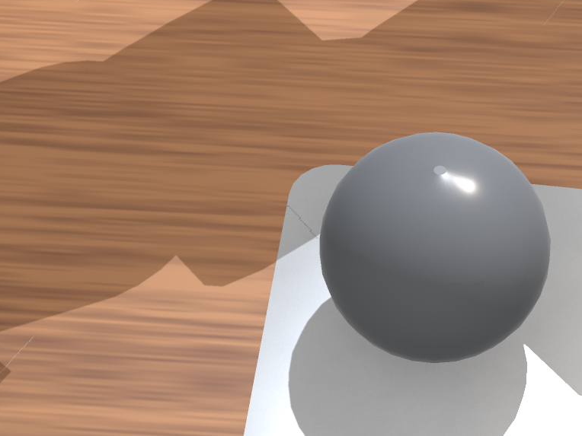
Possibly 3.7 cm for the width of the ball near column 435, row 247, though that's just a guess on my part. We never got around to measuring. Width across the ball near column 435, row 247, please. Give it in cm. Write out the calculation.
Distance ≈ 58.1 cm
Edge pixels: (320, 247), (549, 247)
Span in the image = 549 − 320 = 229 px
Focal length ≈ 2050 px
Physical span = distance × span in the image / focal length = 58.1 × 229 / 2050 = 6.5 cm
